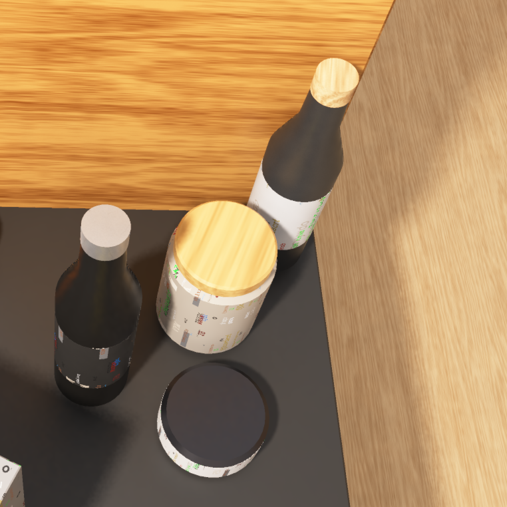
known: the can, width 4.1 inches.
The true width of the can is 4.1 inches.
